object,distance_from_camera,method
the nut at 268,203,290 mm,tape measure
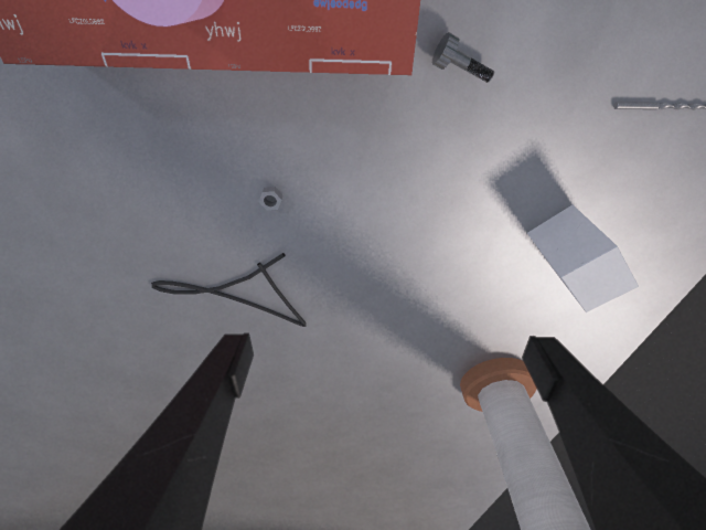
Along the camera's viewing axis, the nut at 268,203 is 290 mm out.
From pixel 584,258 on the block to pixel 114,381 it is 504 mm.
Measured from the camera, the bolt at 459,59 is 224 mm away.
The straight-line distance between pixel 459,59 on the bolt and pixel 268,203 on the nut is 168 mm.
